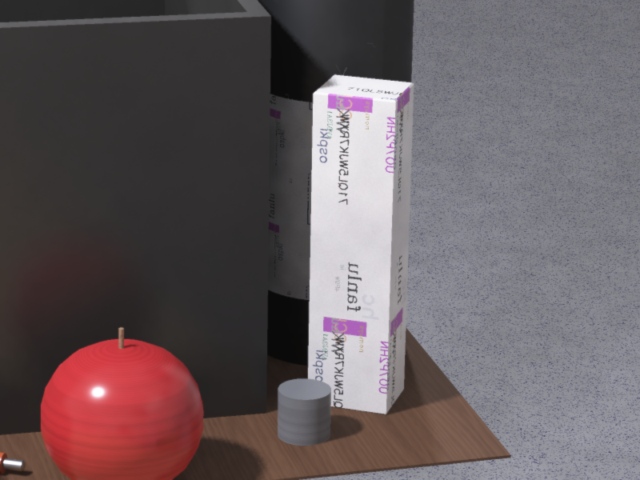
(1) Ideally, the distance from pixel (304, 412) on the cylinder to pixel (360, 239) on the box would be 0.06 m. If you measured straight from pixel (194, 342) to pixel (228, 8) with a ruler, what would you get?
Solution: ~0.18 m.
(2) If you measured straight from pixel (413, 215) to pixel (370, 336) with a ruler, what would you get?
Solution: ~2.89 m.
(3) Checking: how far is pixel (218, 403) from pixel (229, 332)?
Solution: ~0.04 m.
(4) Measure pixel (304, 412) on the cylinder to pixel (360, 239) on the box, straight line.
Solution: ~0.1 m.
